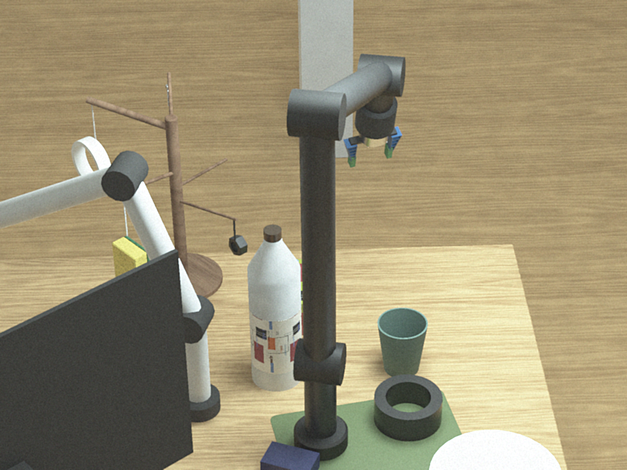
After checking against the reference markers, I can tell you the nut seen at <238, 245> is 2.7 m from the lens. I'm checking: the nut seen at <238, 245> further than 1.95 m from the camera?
Yes.

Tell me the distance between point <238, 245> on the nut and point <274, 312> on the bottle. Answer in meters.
Approximately 0.2 m.

